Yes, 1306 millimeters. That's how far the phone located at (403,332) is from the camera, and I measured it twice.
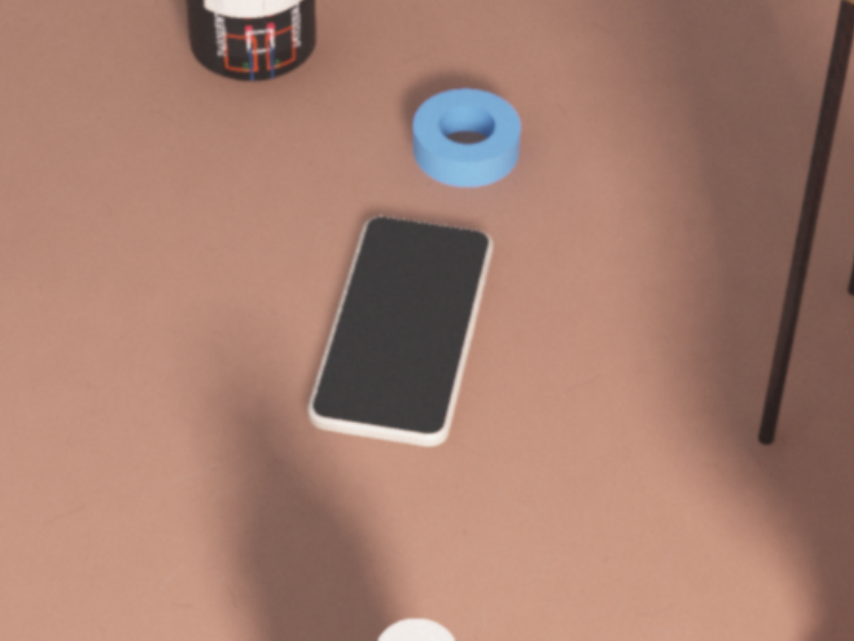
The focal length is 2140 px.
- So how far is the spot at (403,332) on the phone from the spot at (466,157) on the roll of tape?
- It comes to 148 millimeters.
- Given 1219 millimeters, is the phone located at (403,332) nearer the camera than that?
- No
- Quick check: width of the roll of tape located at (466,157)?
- 69 millimeters wide.
